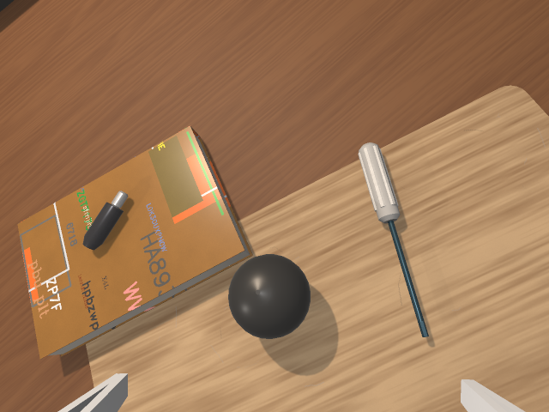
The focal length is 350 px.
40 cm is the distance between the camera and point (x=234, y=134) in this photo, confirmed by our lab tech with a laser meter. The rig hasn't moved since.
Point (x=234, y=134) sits 40 cm from the camera.
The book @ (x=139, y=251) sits 35 cm from the camera.
